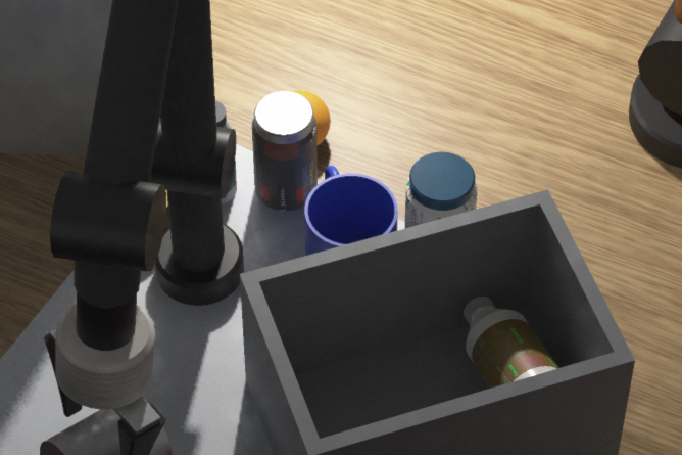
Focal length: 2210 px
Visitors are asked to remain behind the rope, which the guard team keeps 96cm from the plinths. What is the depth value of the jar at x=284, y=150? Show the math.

Real size ≈ 6.3 cm
Opposite edges: (253, 150), (317, 150)
Size in the image = 317 - 253 = 64 px
Depth = focal length * real size / size in the image = 2210 * 6.3 / 64 = 217.5 cm
